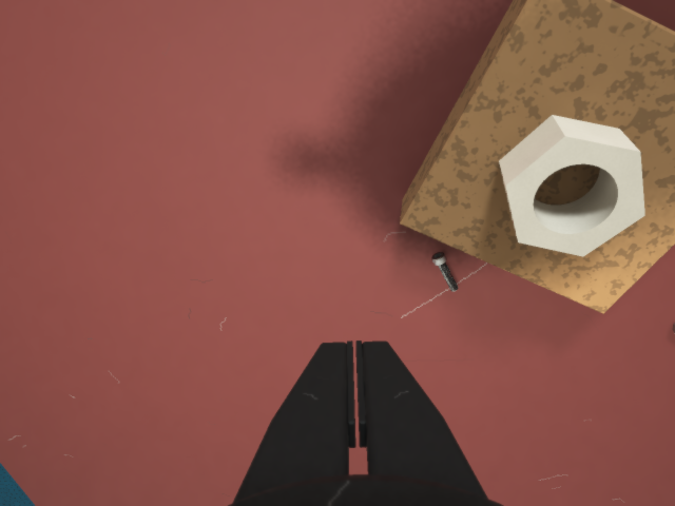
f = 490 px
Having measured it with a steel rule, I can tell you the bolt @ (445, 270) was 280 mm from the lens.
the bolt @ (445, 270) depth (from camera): 280 mm
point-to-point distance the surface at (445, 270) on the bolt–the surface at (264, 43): 154 mm
